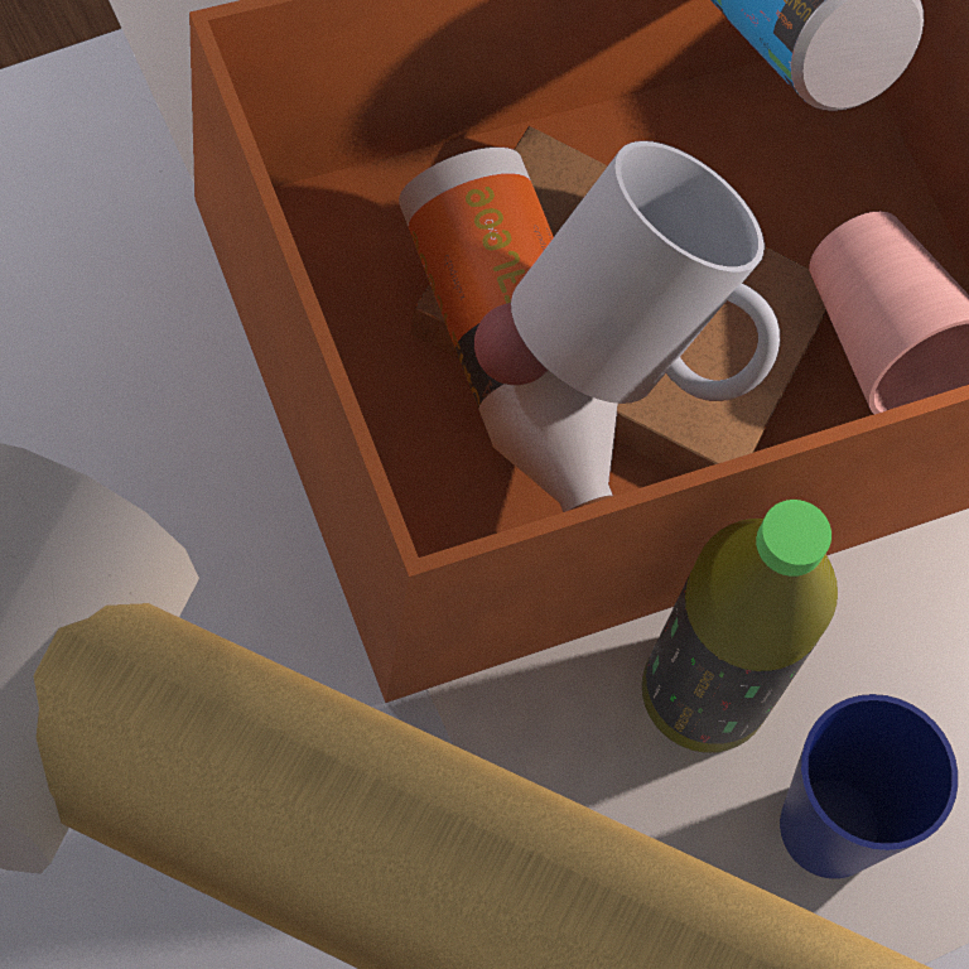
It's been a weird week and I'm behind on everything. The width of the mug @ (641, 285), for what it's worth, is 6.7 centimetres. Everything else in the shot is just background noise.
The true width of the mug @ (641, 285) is 6.7 centimetres.
